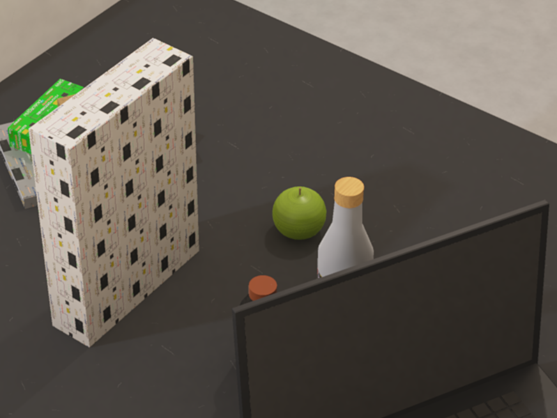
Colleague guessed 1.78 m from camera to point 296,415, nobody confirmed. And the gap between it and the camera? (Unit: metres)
1.62

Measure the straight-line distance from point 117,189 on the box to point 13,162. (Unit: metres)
0.34

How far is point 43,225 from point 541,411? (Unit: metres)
0.57

